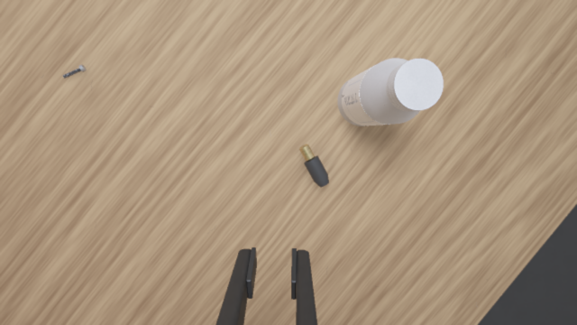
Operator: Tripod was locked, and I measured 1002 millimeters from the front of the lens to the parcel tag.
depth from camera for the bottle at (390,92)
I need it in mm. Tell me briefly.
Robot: Along the camera's viewing axis, the bottle at (390,92) is 215 millimeters out.
